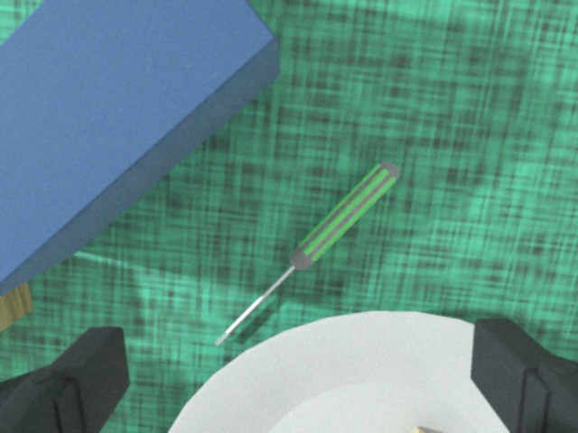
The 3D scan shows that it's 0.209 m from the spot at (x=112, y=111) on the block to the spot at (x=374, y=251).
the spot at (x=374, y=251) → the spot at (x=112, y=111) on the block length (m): 0.209
